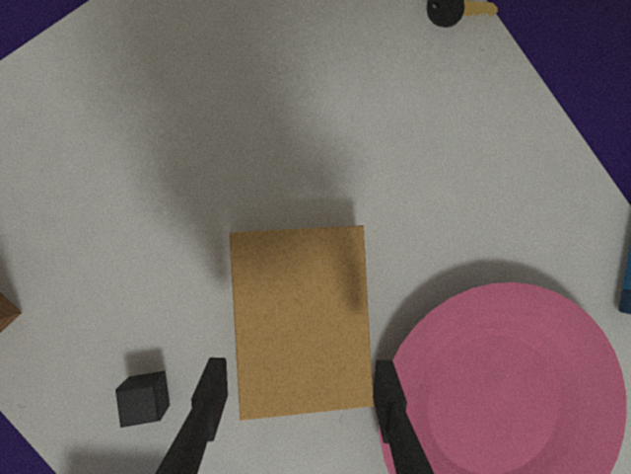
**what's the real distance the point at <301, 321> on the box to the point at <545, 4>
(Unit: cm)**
23.4 cm

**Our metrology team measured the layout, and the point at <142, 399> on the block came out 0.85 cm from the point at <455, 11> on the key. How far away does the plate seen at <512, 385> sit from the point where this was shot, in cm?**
21.2 cm

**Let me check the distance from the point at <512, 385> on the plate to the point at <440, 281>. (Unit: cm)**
7.3 cm

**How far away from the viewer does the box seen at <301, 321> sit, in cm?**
18.2 cm

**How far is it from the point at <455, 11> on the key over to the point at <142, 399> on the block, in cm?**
That 0.85 cm doesn't fit this picture. I'd estimate 26.4 cm.

